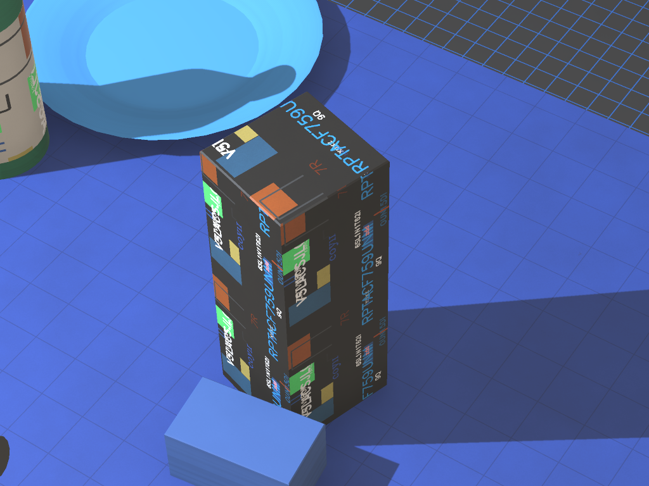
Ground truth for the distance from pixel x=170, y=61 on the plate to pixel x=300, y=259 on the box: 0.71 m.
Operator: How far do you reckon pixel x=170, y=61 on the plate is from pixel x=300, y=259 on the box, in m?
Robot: 0.71
